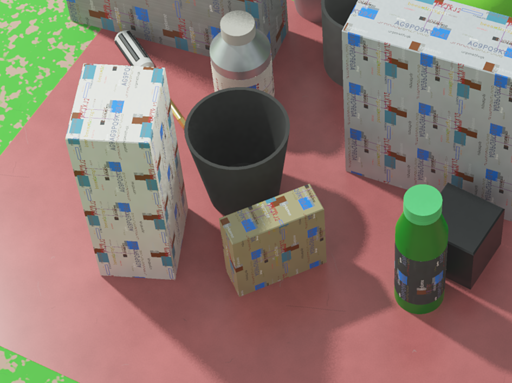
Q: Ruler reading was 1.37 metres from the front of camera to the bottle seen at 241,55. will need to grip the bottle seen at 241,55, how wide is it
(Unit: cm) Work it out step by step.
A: Distance from the camera ≈ 137.0 cm (from the question)
Endpoints: (210, 57), (271, 52)
Size in the image = √((271 − 210)² + (57 − 52)²) = 61 px
Focal length ≈ 1560 px
Physical size = distance from the camera × size in the image ÷ focal length = 137.0 × 61 ÷ 1560 = 5.4 cm
